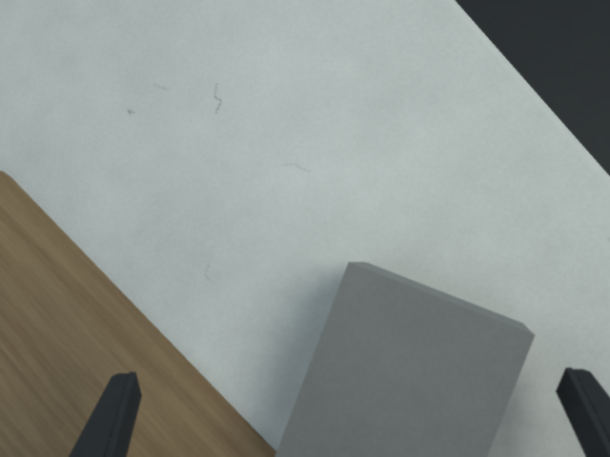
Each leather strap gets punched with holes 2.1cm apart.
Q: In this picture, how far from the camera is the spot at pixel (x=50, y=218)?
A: Approximately 16.8cm.
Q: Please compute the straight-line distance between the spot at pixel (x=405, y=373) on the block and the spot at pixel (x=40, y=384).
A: Approximately 11.1cm.
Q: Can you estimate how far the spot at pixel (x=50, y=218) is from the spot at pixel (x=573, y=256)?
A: Approximately 14.3cm.
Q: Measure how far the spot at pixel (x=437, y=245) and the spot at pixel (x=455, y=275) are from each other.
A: Approximately 0.8cm.
